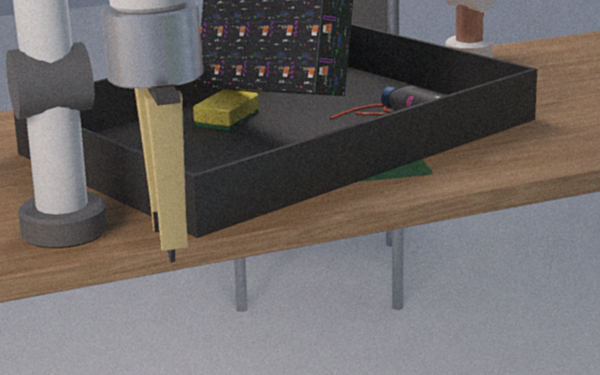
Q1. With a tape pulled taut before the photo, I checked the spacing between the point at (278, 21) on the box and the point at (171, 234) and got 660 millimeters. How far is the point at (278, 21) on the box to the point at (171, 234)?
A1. 660 millimeters.

